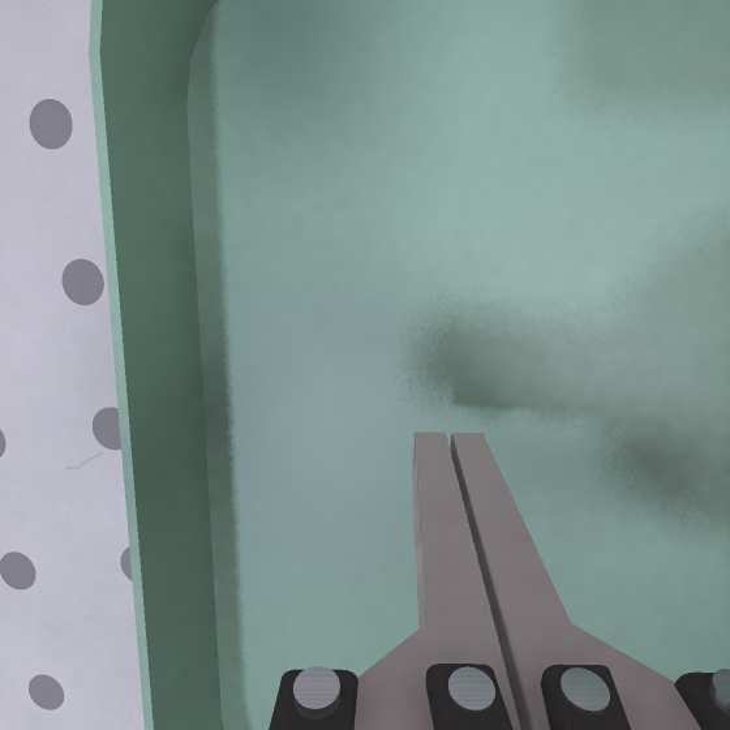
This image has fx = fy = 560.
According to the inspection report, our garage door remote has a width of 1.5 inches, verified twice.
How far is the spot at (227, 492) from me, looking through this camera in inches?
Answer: 5.9 inches
